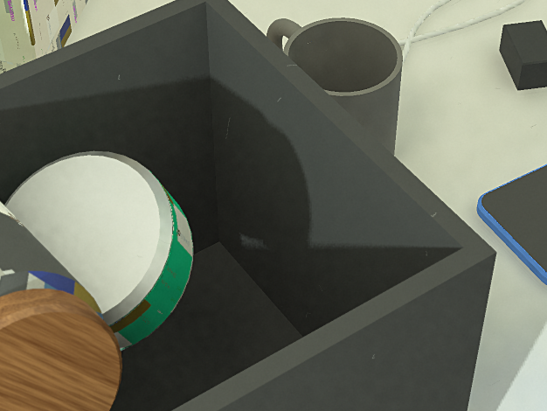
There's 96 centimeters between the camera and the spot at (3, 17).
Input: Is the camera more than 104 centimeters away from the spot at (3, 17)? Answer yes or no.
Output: no
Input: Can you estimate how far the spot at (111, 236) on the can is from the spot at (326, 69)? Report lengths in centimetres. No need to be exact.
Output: It comes to 32 centimeters.
